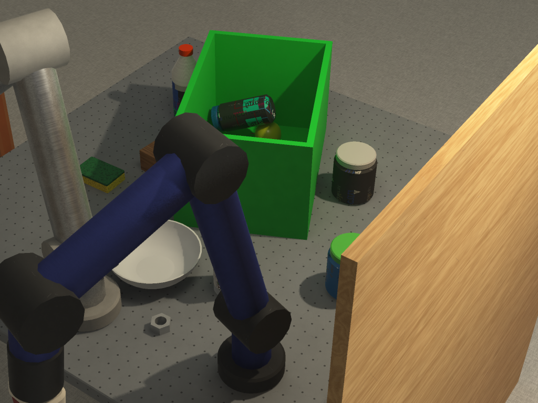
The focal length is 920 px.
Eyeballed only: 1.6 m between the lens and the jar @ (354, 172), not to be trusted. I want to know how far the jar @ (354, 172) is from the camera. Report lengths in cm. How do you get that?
Actual size ≈ 8.3 cm
Endpoints: (333, 171), (375, 174)
Size in the image = √((375 − 333)² + (174 − 171)²) = 42 px
Depth = focal length × actual size / size in the image = 920 × 8.3 / 42 = 181.8 cm
